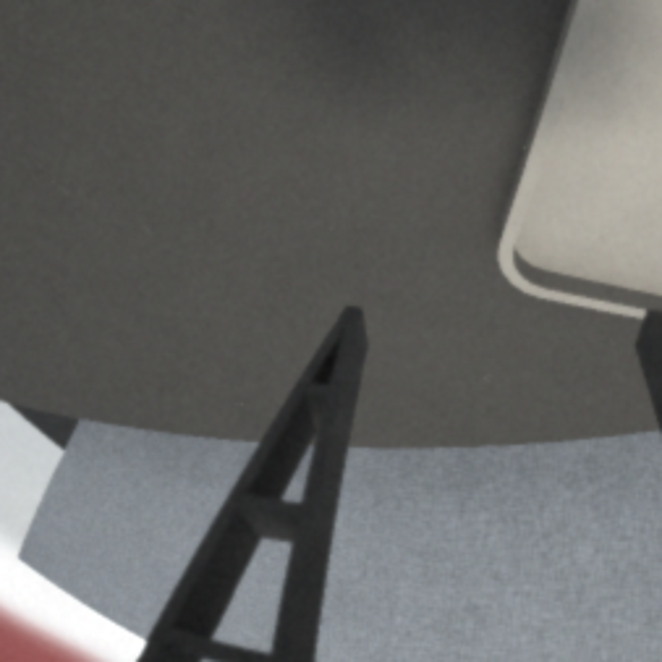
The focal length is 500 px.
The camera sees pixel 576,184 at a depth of 17 cm.
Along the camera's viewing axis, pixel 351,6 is 15 cm out.
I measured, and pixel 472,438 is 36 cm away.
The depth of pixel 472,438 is 36 cm.
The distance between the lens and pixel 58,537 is 97 cm.
